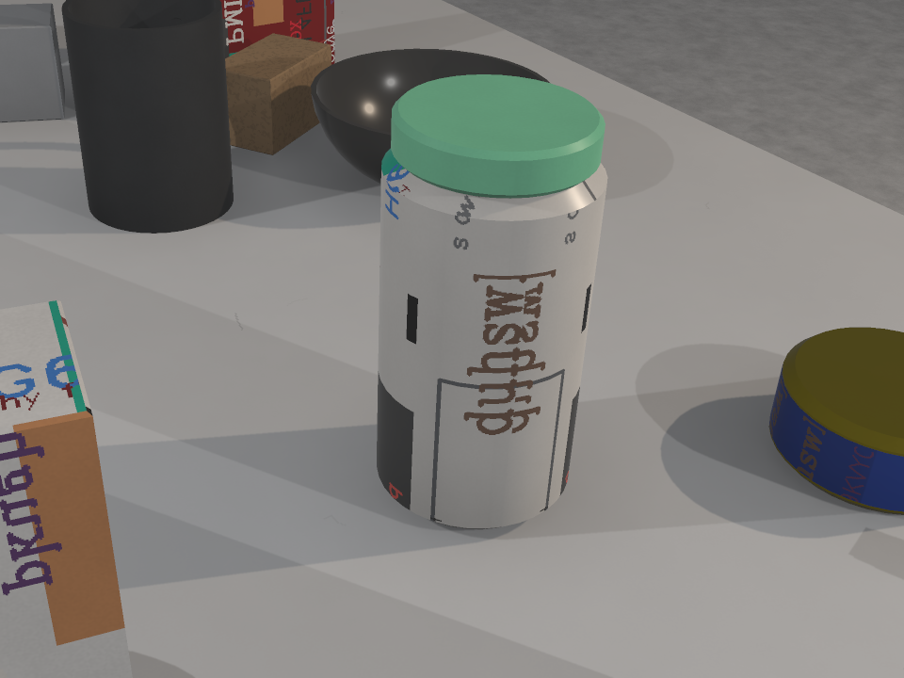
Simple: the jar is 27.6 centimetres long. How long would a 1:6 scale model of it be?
That comes to 4.6 centimetres.
